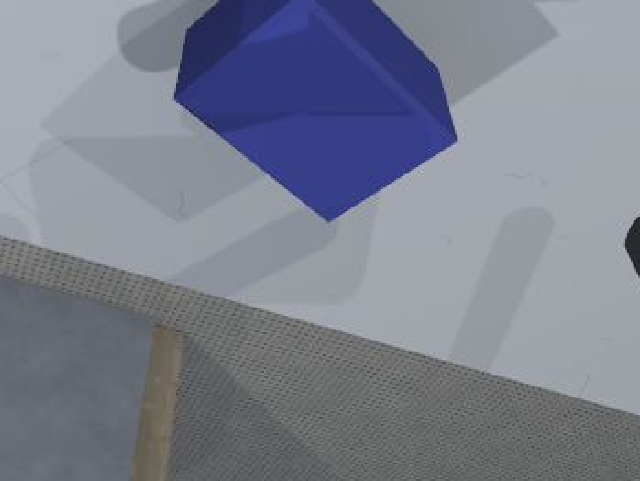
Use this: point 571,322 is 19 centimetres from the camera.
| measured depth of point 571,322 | 19 centimetres. |
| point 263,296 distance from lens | 18.1 centimetres. |
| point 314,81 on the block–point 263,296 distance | 8 centimetres. |
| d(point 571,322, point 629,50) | 7.6 centimetres. |
